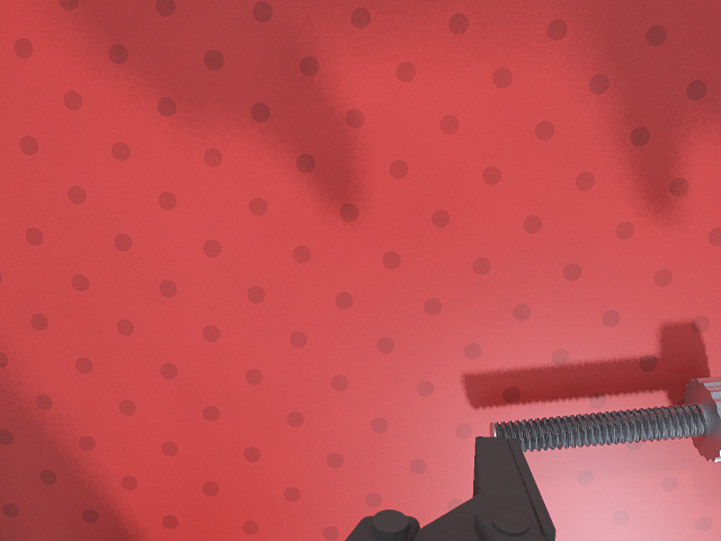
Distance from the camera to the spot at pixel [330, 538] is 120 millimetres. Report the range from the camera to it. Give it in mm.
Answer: 120 millimetres
